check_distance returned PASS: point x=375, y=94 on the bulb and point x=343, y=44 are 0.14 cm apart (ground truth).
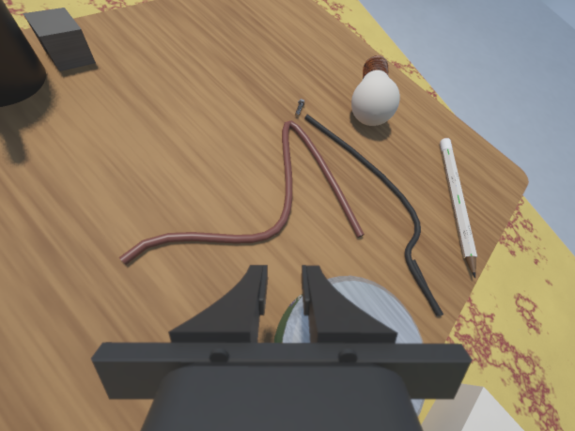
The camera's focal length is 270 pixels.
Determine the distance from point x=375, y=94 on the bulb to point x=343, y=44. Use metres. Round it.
I think there's been a mix-up: it looks like 0.14 meters, not 0.14 cm.
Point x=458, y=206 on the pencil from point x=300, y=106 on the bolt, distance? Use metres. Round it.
0.17 meters
